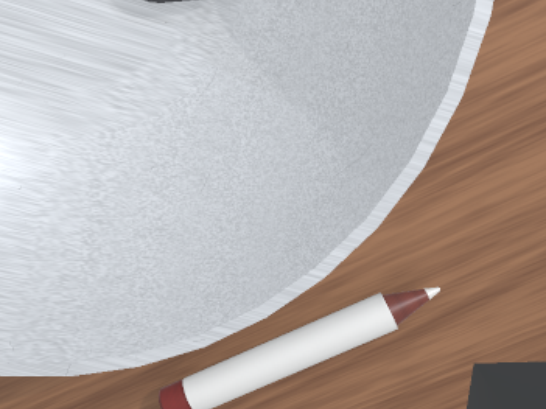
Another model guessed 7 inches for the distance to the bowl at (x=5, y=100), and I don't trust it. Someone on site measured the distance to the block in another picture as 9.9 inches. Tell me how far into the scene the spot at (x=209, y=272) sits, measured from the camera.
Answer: About 5.9 inches
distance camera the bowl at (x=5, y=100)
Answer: About 6.5 inches
